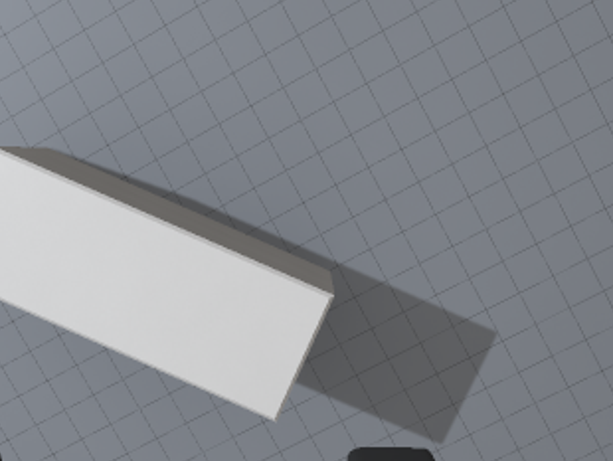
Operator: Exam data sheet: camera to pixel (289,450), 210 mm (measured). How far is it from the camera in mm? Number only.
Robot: 210
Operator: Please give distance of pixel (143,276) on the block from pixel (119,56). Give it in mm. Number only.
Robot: 62
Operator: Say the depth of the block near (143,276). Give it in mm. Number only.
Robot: 169
